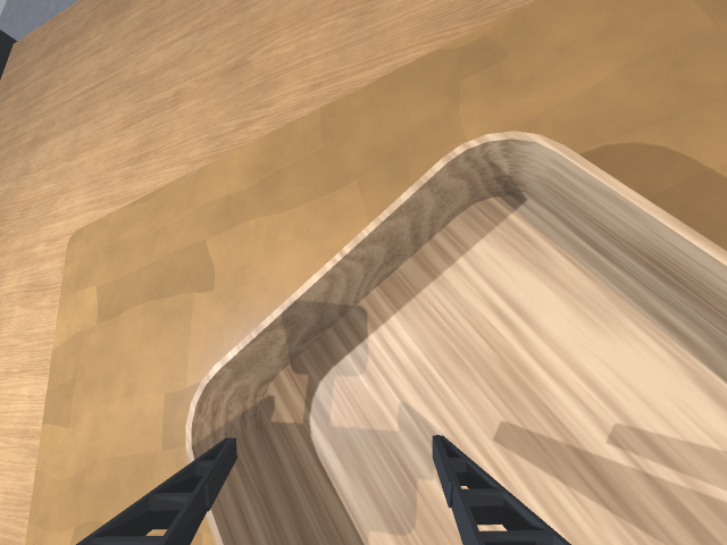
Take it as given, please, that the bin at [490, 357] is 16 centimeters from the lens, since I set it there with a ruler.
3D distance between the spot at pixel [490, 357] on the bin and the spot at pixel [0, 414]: 41 centimeters
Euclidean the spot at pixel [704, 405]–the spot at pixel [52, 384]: 41 centimeters
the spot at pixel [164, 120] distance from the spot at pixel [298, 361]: 28 centimeters
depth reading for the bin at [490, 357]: 16 centimeters
